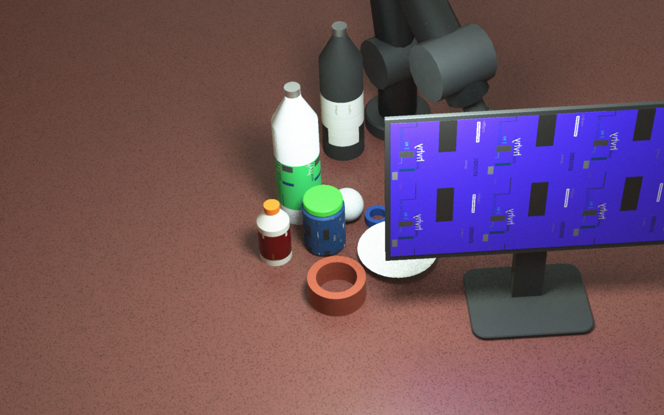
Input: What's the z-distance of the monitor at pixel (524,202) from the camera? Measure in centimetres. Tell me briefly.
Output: Looks like 204 centimeters.
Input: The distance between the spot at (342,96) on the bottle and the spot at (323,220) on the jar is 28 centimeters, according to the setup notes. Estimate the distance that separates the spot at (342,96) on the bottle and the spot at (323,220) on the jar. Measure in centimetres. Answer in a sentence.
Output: That's given as 28 centimeters.
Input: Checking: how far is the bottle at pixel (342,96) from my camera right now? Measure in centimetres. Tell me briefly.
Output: 232 centimeters from the camera.
